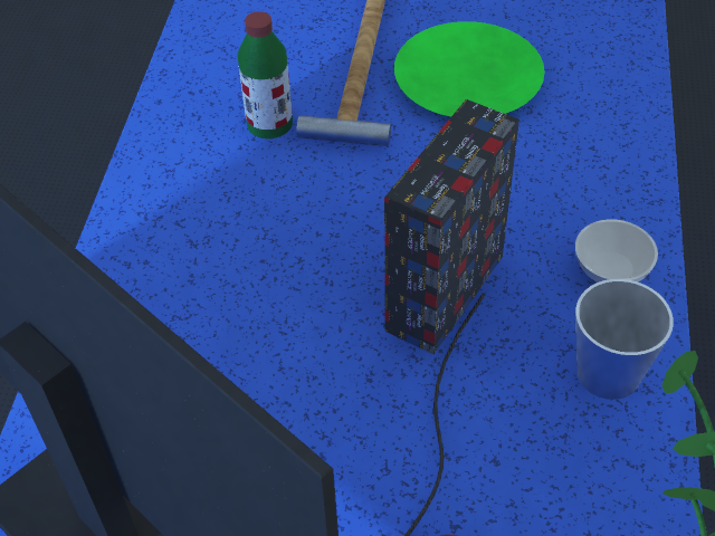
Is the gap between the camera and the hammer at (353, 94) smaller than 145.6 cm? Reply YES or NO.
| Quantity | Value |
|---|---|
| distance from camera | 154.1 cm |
NO
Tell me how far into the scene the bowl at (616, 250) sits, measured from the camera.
137.3 cm
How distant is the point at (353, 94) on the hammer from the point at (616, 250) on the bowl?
43.6 cm
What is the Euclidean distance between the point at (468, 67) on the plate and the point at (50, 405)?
92.6 cm
